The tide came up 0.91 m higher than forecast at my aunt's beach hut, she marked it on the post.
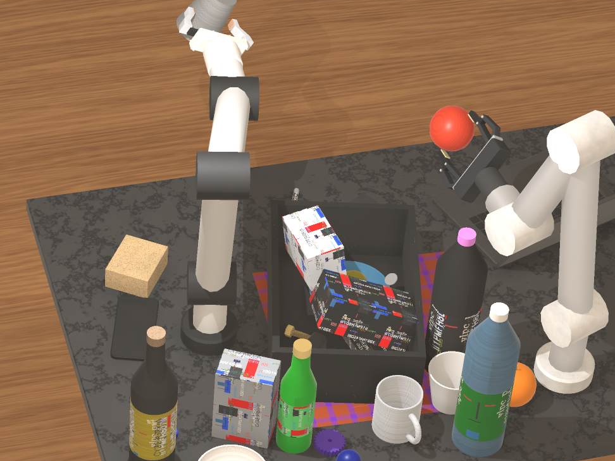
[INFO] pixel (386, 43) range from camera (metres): 6.02
